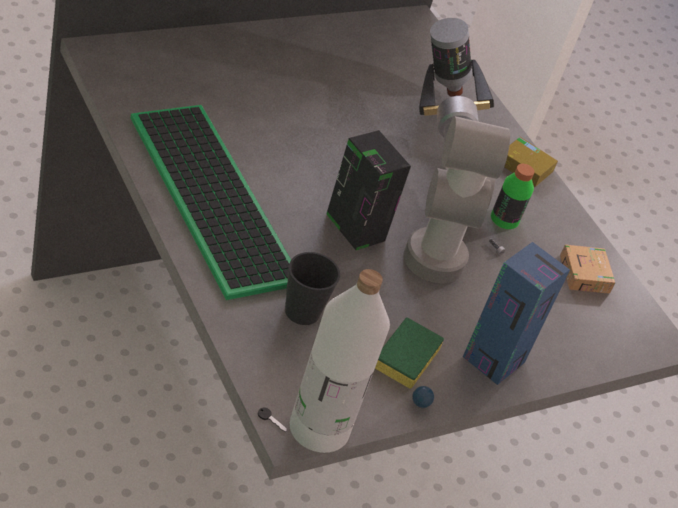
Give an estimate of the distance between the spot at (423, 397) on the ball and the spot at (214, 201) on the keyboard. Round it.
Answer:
about 49 cm
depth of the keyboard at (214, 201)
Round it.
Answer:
about 217 cm
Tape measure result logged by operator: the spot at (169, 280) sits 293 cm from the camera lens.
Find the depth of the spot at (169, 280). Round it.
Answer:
293 cm
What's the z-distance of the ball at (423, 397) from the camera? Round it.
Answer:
about 196 cm
